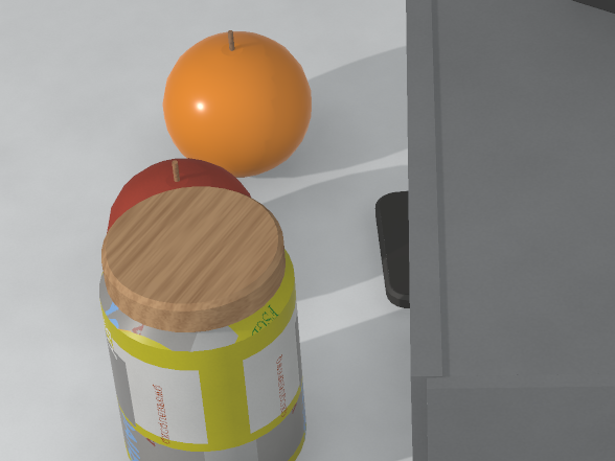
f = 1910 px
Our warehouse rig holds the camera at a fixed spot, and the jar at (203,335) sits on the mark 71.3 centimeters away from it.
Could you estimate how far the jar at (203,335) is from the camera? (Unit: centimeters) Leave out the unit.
71.3
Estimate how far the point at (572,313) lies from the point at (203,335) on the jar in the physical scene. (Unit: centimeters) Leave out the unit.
27.2
